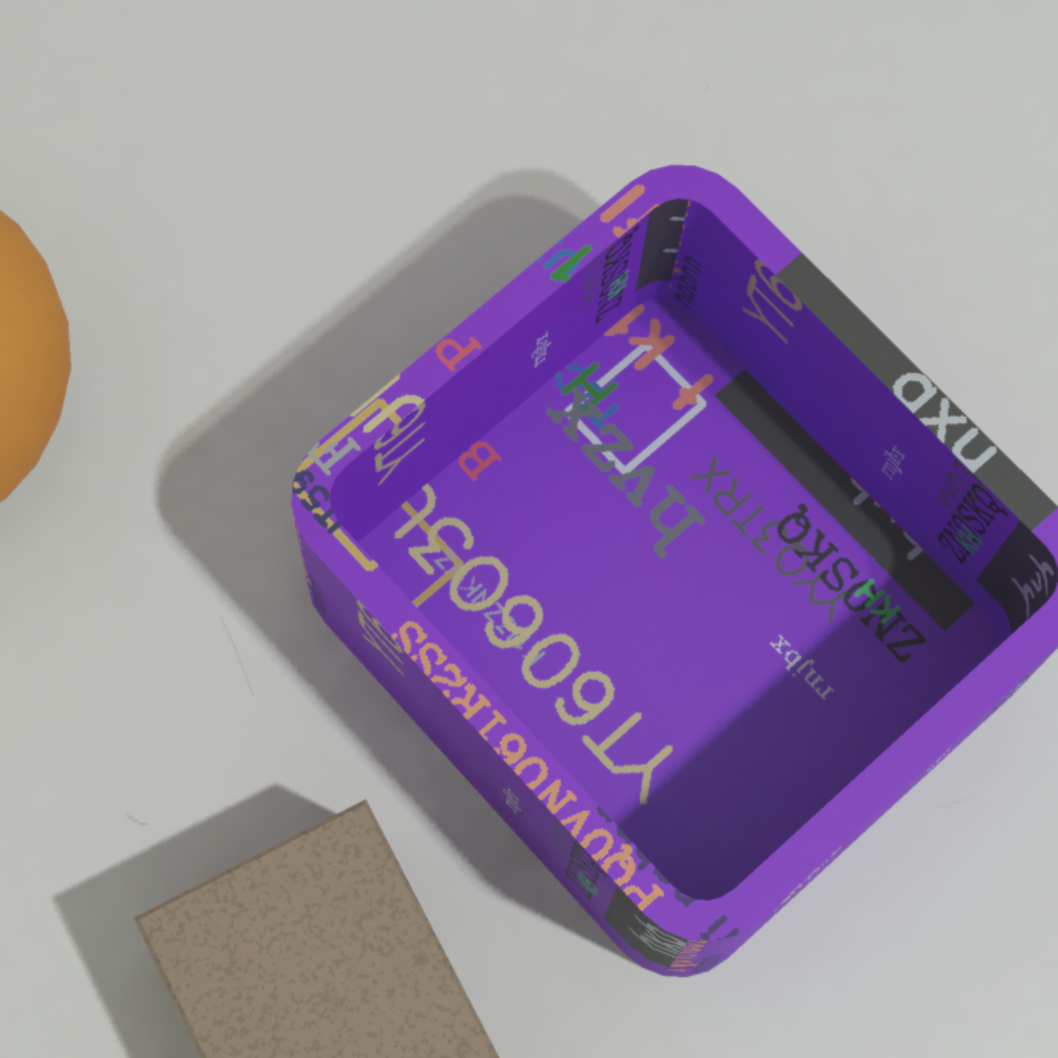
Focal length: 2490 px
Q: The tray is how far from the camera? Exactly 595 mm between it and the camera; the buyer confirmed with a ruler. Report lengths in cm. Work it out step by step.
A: Distance = 59.5 cm (given)
There's nothing to calculate: the depth is 59.5 cm.
